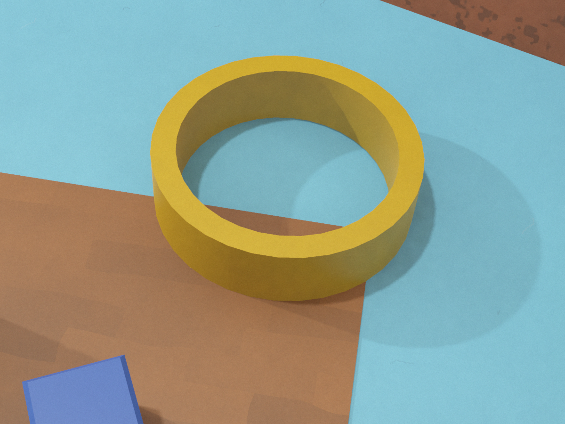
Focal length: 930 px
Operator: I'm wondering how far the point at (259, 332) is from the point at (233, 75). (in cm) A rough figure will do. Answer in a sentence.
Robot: Between the point at (233, 75) and the point at (259, 332), the distance is 10 cm.
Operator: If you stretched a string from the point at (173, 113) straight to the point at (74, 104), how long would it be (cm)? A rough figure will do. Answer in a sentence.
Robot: From the point at (173, 113) to the point at (74, 104) it is 6 cm.
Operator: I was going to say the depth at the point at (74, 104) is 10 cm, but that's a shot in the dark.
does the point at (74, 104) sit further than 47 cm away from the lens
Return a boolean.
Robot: false
